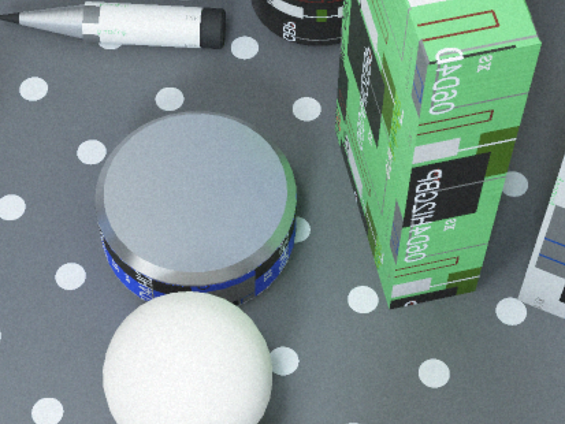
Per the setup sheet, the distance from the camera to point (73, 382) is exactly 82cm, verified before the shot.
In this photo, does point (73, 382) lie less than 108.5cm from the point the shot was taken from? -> Yes.
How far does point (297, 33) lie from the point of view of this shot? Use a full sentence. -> The z-distance from the camera to point (297, 33) is 91.4cm.
